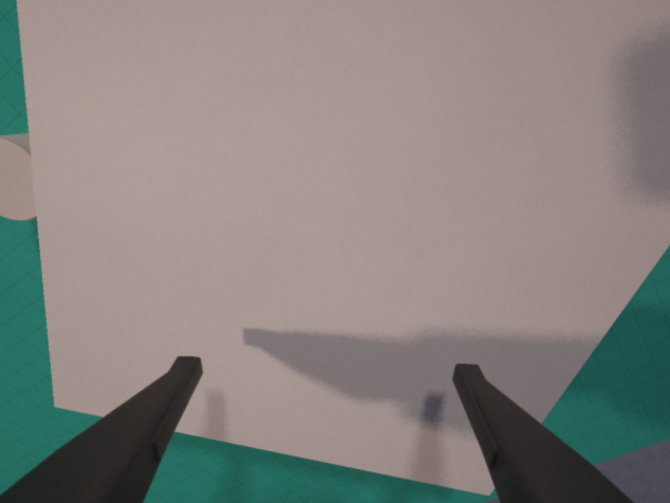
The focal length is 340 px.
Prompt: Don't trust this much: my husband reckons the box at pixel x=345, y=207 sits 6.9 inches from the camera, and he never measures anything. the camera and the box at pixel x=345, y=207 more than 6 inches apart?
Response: no

